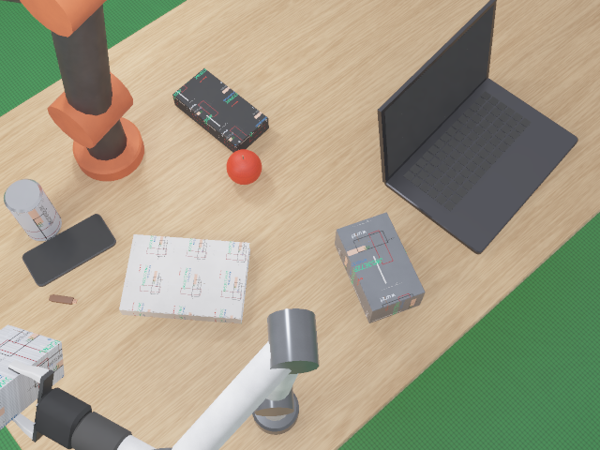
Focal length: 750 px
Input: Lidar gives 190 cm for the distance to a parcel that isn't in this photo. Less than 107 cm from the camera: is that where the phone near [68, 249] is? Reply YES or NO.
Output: NO
